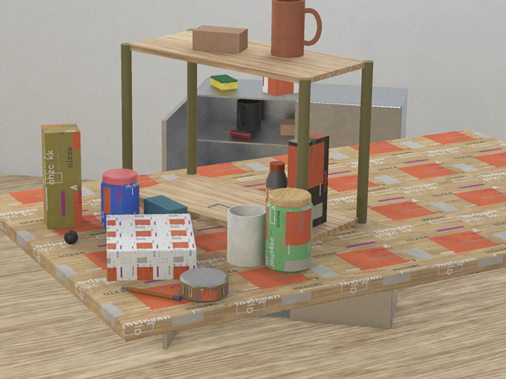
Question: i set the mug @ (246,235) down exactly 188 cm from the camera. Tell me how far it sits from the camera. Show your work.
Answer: Distance from the camera ≈ 188.0 cm (your figure)
So the depth is 188.0 cm.
